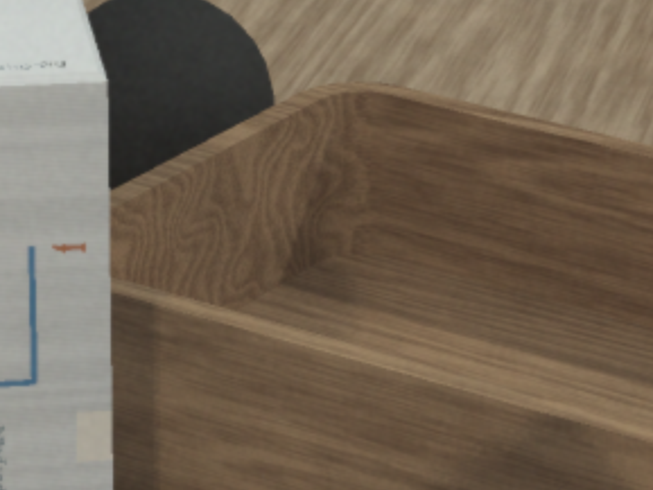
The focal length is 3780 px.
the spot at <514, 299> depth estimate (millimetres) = 662
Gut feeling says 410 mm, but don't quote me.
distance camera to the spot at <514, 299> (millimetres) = 662
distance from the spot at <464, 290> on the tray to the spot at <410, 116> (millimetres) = 32
